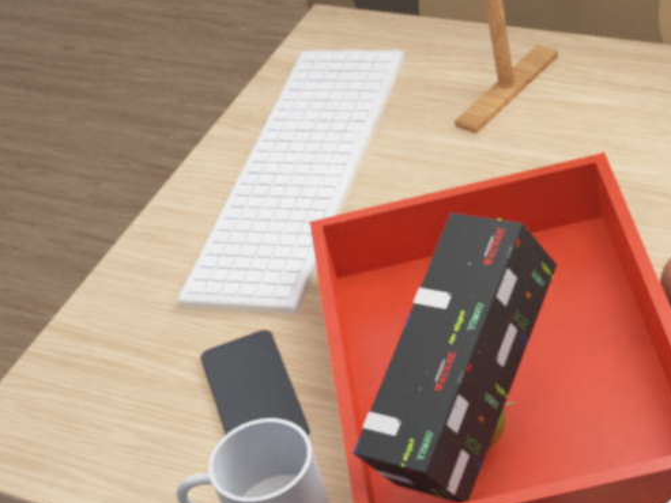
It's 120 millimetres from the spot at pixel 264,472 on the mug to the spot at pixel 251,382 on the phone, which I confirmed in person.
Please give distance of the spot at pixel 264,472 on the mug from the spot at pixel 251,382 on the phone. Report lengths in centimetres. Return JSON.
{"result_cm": 12}
